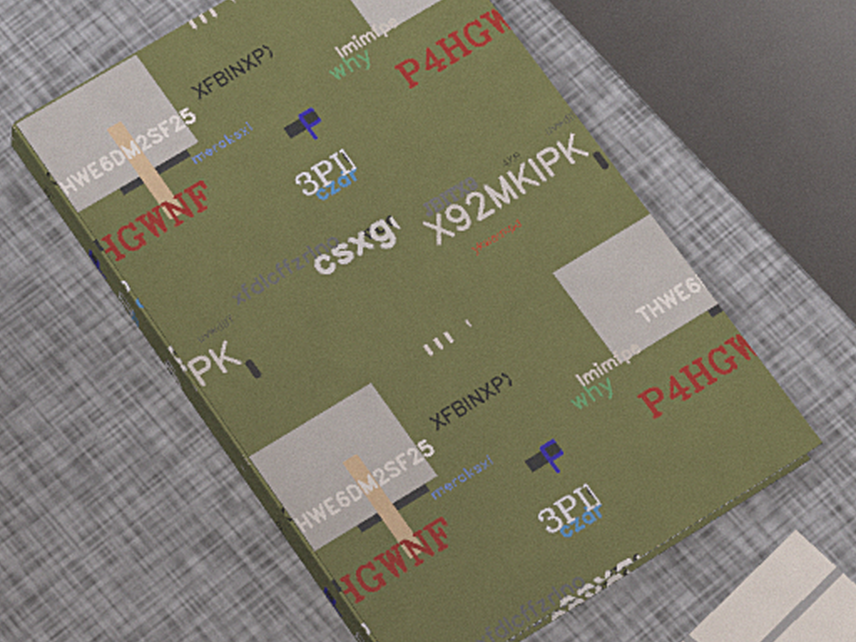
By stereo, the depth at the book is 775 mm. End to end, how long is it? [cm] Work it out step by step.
Distance from the camera ≈ 77.5 cm (from the question)
Edge pixels: (216, 6), (616, 579)
Size in pixels = √((616 - 216)² + (579 - 6)²) = 699 px
Focal length ≈ 3340 px
True size = distance from the camera × size in pixels / focal length = 77.5 × 699 / 3340 = 16.2 cm
